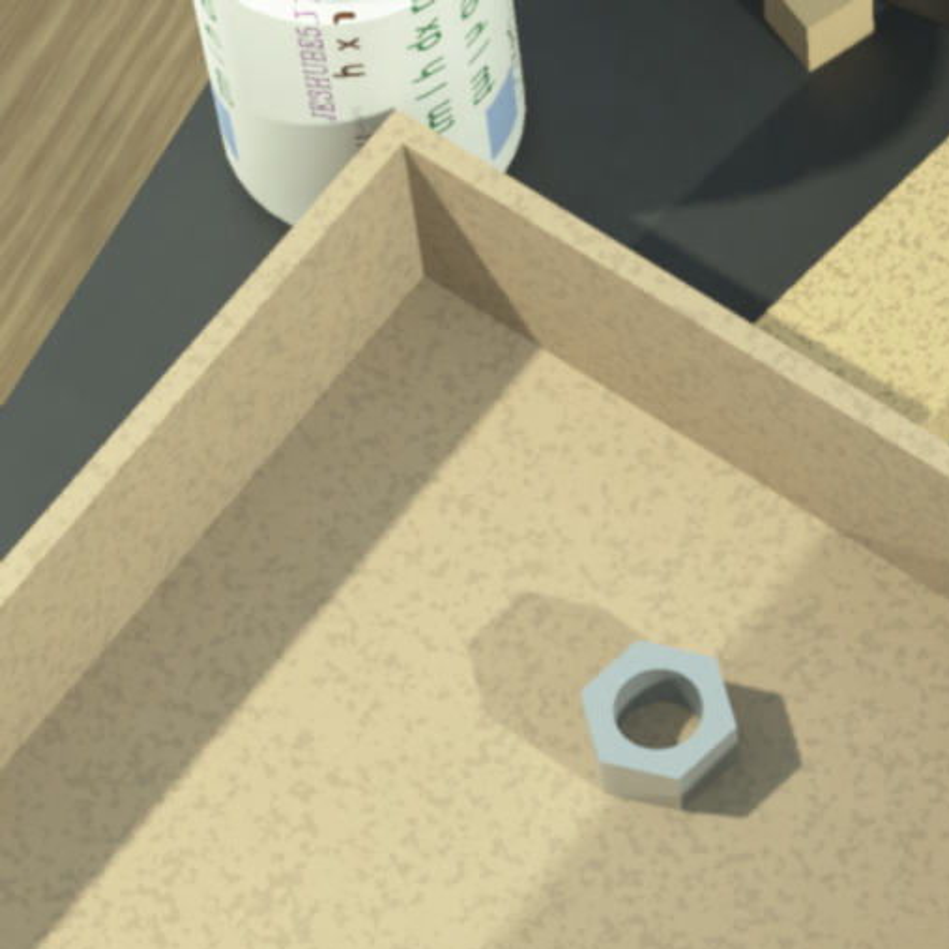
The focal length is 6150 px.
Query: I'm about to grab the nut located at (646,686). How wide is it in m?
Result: 0.04 metres
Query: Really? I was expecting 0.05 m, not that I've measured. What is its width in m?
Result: 0.04 metres
